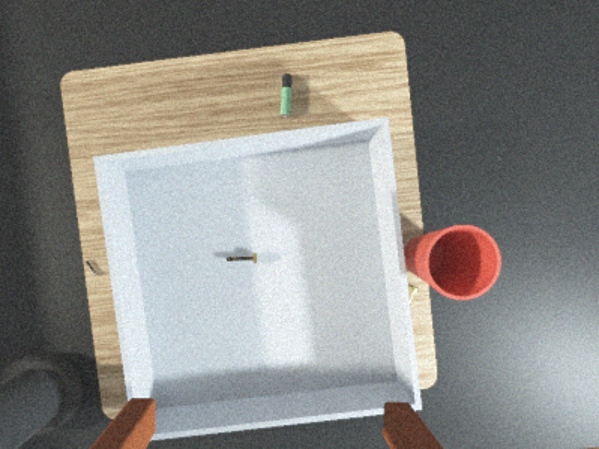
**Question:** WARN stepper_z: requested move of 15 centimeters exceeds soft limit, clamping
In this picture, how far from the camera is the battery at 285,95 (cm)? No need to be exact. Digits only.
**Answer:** 41

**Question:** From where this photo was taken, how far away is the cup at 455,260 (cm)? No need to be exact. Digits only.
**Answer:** 40

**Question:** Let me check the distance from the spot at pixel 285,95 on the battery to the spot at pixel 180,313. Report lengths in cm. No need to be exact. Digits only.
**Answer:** 27

